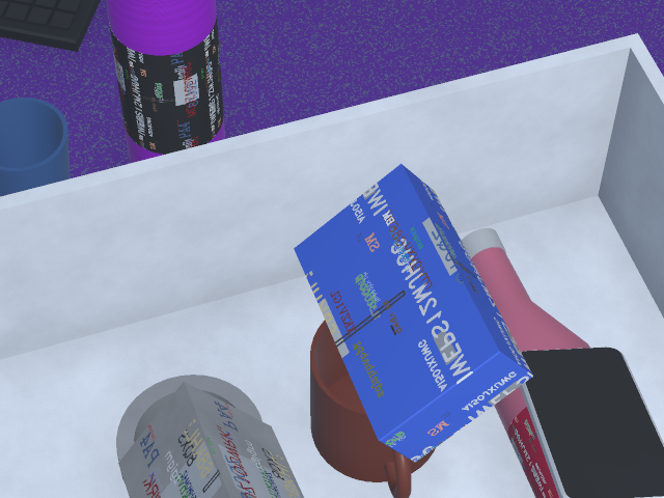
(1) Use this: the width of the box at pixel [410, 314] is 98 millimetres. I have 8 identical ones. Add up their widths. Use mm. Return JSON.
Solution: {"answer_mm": 784}
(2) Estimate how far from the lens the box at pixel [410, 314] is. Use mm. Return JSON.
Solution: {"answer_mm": 1038}
